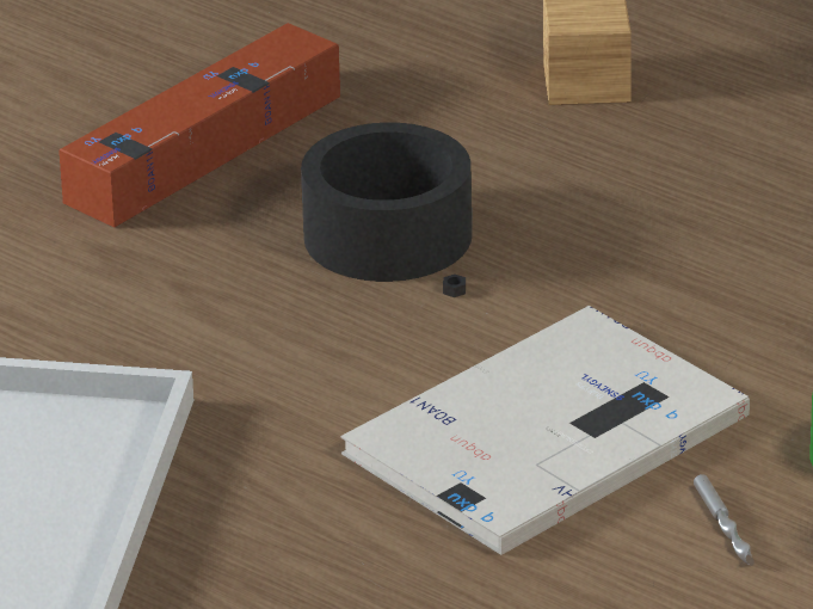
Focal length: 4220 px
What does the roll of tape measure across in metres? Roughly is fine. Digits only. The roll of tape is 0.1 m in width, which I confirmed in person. 0.1
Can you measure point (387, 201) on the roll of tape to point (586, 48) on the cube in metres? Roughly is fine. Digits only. 0.2
